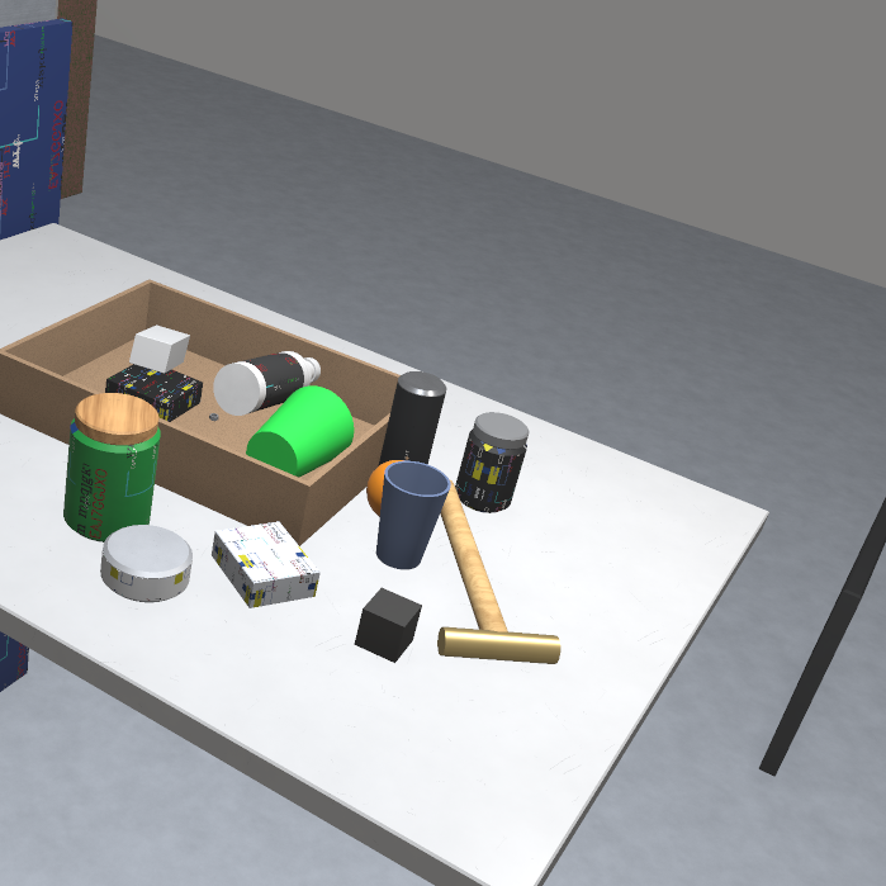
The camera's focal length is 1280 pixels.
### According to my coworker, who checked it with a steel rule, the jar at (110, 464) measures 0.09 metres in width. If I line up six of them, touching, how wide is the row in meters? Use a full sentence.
Going by the figure you gave, it's 0.54 metres.

